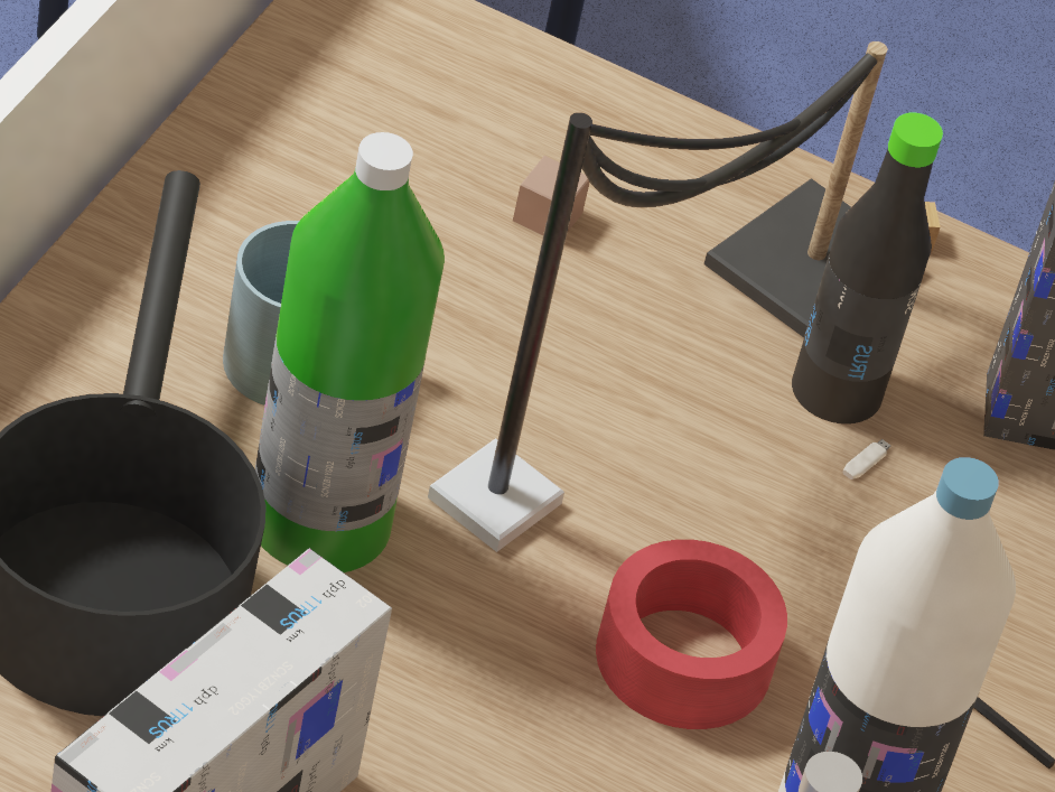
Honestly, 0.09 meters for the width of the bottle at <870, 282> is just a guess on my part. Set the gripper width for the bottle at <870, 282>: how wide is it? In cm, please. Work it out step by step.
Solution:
Distance ≈ 244.8 cm
Edges: (829, 253), (921, 281)
Apparent size = √((921 - 829)² + (281 - 253)²) = 96 px
Focal length ≈ 3950 px
Real size = distance · apparent size / focal length = 244.8 · 96 / 3950 = 5.9 cm
